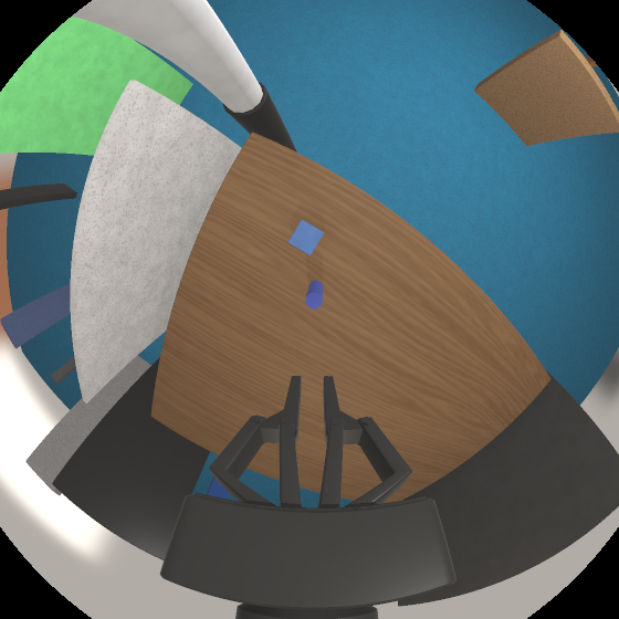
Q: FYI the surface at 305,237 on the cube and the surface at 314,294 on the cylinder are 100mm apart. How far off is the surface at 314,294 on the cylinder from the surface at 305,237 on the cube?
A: It's 100mm, as stated.
